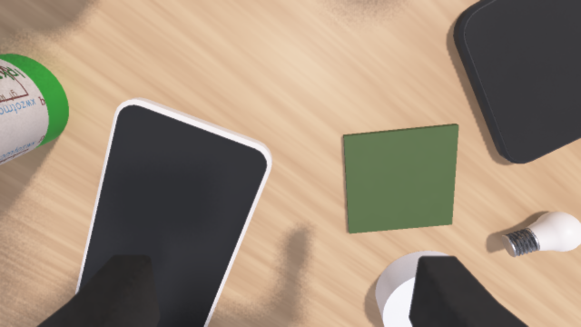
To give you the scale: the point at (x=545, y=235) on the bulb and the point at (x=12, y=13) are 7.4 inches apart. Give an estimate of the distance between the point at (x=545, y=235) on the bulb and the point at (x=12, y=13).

7.4 inches

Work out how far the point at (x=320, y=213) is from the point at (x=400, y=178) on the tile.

1.2 inches

